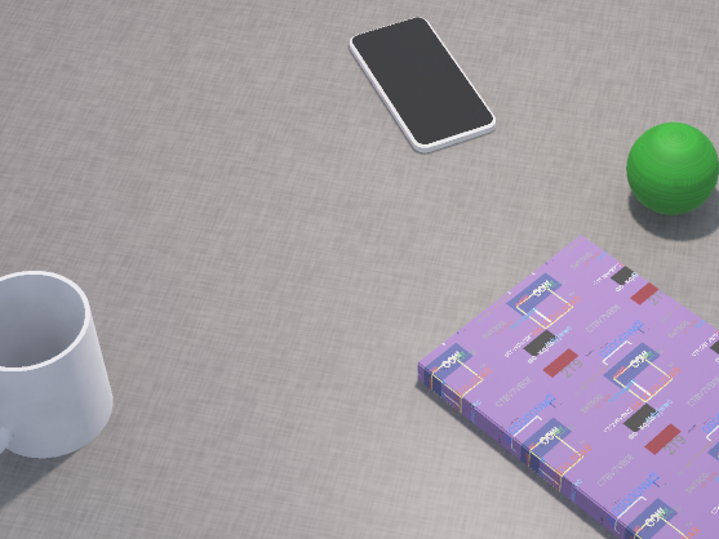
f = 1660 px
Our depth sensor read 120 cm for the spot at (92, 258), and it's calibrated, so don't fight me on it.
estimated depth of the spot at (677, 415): 106 cm
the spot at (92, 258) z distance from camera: 120 cm
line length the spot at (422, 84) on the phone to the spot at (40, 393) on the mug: 42 cm
